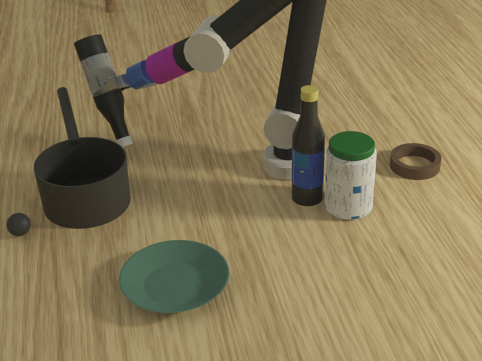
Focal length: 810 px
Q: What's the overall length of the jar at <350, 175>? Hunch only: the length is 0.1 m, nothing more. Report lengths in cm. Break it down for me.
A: Distance ≈ 145.0 cm
Endpoints: (348, 219), (352, 131)
Size in pixels = √((352 − 348)² + (219 − 131)²) = 88 px
Real size = distance × size in pixels / focal length = 145.0 × 88 / 810 = 15.8 cm
